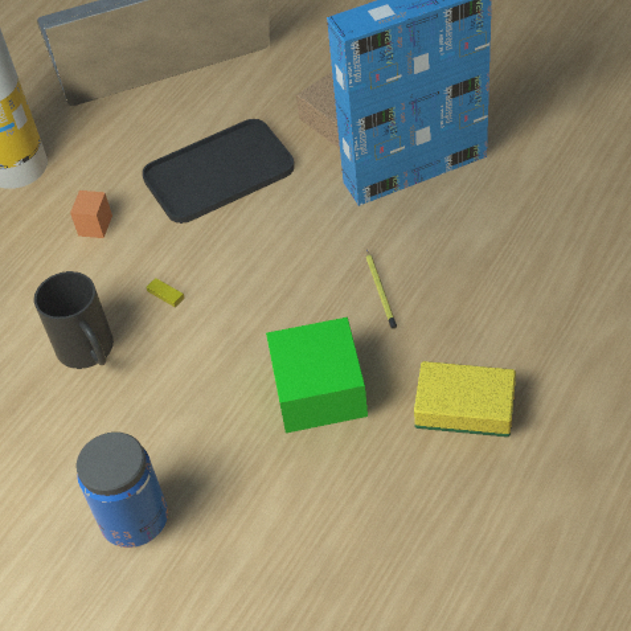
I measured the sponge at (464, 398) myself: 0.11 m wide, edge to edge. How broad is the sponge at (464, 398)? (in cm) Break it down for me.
Physical size = 11.0 cm, as given
Answer: 11.0 cm
